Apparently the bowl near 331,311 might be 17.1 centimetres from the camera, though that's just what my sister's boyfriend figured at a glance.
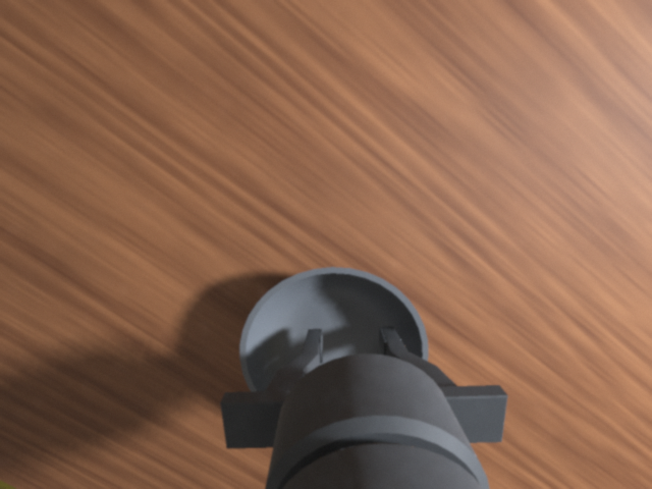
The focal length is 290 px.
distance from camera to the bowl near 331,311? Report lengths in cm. 16.5 centimetres.
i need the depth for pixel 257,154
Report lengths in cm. 15 centimetres.
